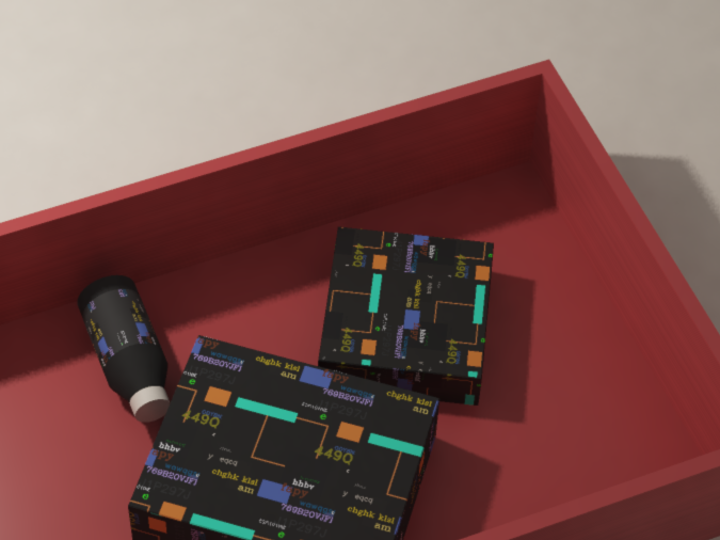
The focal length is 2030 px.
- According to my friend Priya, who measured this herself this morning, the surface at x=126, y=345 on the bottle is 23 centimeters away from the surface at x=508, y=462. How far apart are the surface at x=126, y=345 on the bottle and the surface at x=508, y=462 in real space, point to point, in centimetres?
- 23 centimeters.
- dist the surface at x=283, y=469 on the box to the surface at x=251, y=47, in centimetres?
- 36 centimeters.
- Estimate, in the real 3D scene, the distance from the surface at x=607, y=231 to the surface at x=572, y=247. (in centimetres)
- 6 centimeters.
